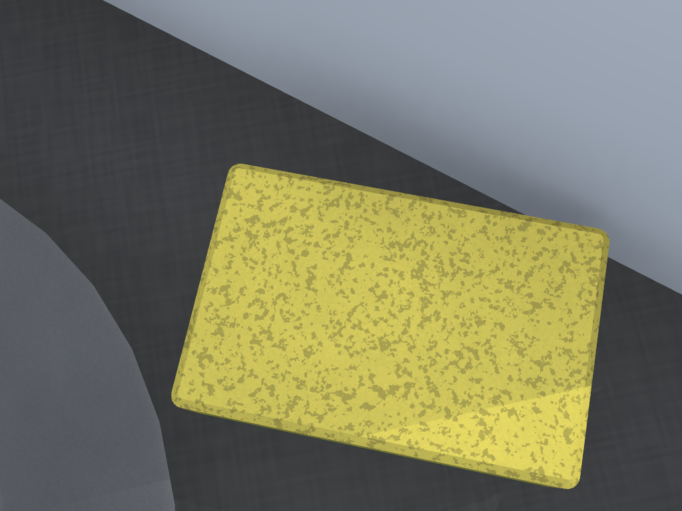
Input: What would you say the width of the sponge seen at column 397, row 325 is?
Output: 6.1 centimetres
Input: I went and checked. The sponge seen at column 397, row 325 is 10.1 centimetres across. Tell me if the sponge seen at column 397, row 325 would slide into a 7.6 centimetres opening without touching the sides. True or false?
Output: False.
